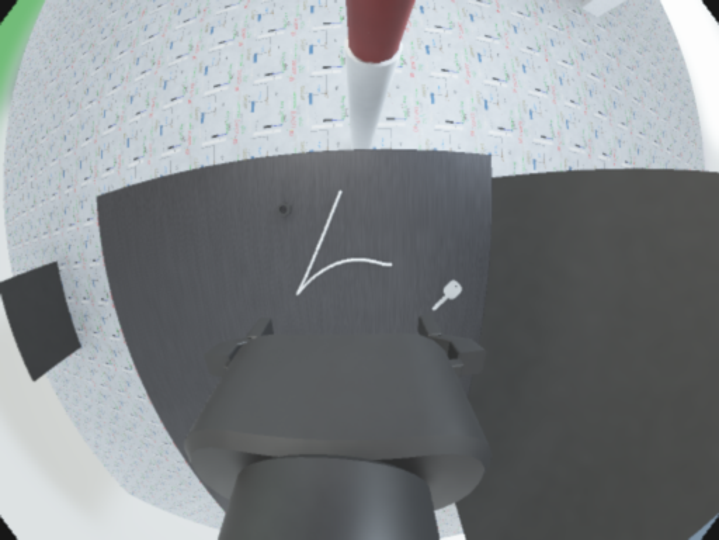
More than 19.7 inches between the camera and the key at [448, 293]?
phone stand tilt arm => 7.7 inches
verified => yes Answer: No.
